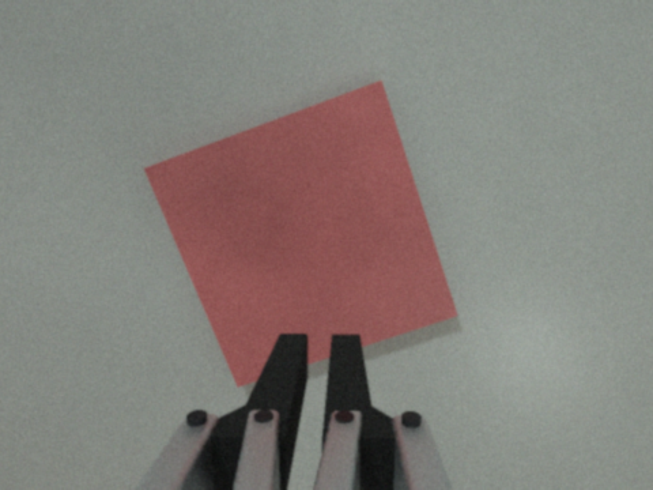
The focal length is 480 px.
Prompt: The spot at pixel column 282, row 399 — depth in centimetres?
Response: ~12.1 cm

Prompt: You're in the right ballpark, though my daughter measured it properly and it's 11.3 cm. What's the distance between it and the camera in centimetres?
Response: 11.3 cm

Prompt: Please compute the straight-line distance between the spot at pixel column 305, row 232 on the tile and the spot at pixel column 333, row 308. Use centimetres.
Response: ~3.5 cm

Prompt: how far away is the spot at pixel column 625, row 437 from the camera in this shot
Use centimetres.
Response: ~21.5 cm

